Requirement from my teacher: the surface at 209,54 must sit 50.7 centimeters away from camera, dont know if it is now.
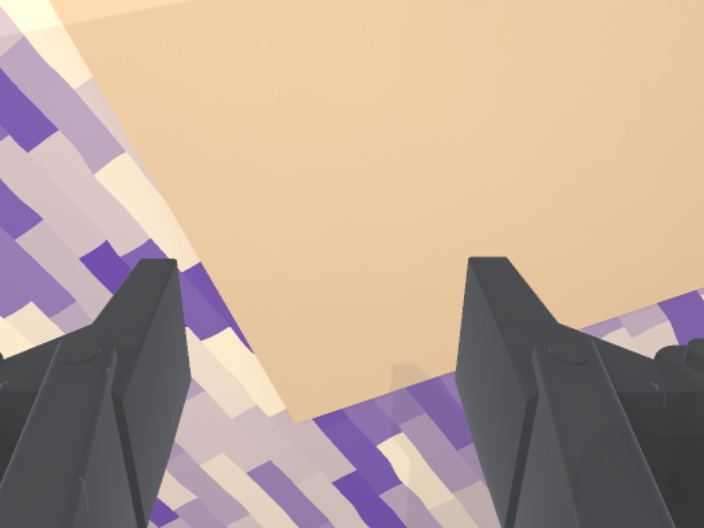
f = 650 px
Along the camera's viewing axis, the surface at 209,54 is 13.6 centimeters out.
